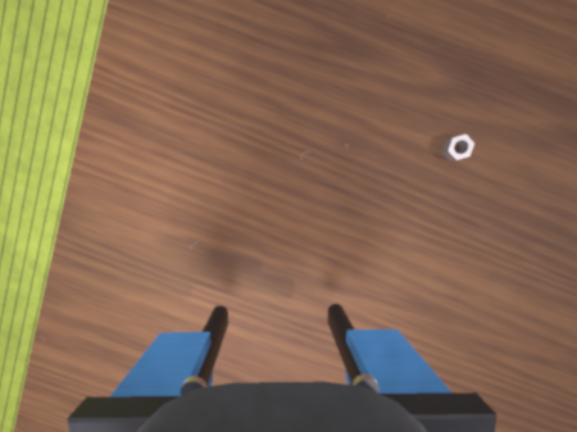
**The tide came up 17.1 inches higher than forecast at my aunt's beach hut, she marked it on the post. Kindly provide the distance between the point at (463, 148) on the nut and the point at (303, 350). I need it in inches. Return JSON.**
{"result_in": 5}

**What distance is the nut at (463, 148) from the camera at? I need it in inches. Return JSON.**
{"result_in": 4.5}

